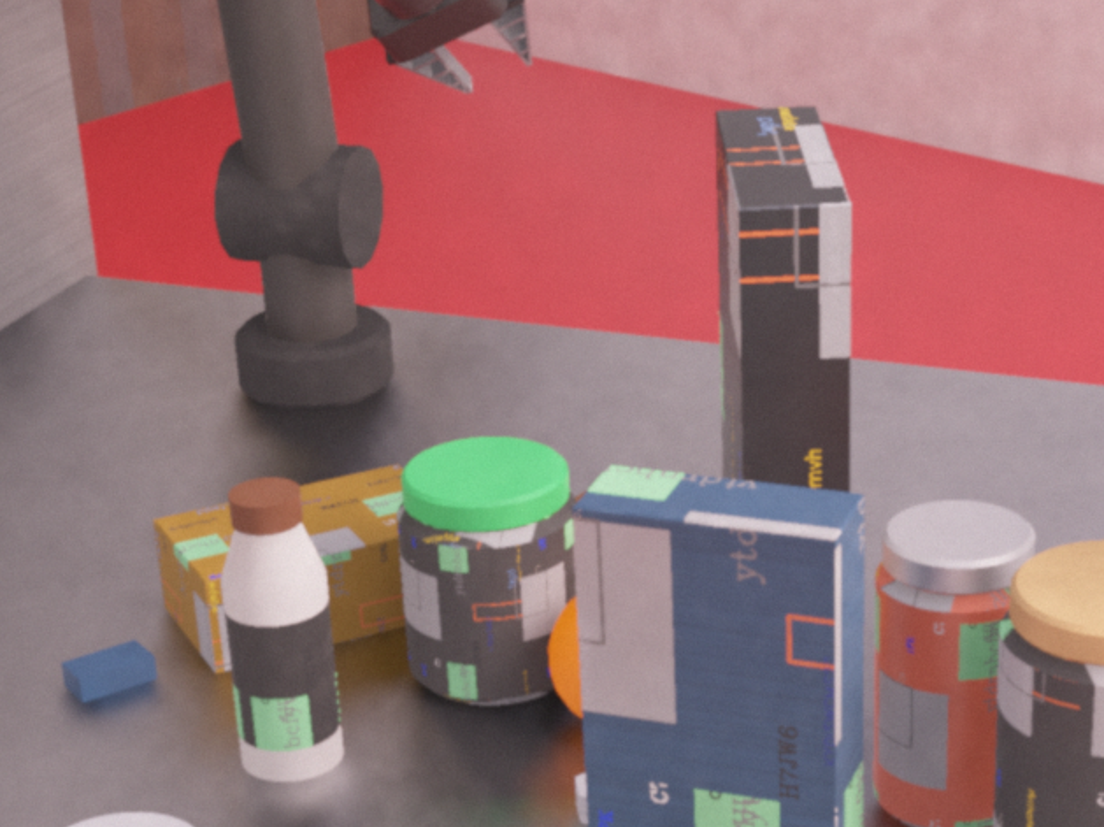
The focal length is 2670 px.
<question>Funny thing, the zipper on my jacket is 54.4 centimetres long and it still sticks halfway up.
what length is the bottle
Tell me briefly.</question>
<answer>My estimate is 13.3 centimetres.</answer>
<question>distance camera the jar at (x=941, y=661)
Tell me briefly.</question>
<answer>Its depth is about 105.2 centimetres.</answer>
